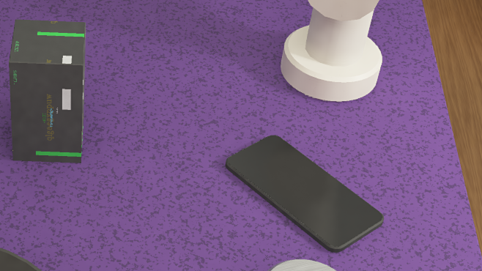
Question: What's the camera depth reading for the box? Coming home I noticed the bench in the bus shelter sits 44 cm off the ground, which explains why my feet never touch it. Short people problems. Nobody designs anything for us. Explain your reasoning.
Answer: Physical size: about 14.4 cm
Endpoints: (44, 161), (47, 20)
Size in the image = sqrt((47 - 44)^2 + (161 - 20)^2) = 141 px
Focal length: about 1010 px
Distance from the camera = focal length * physical size / size in the image = 1010 * 14.4 / 141 = 103.1 cm
